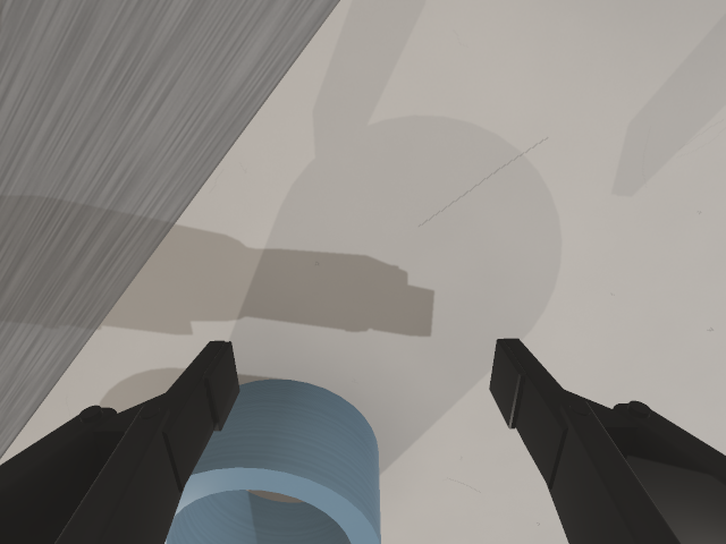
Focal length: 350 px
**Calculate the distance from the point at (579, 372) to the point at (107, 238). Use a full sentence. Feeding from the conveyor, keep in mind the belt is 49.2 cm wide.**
Going straight from the point at (579, 372) to the point at (107, 238) covers 21.6 cm.

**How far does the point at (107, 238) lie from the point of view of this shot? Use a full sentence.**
The camera is separated from the point at (107, 238) by 14.6 cm.

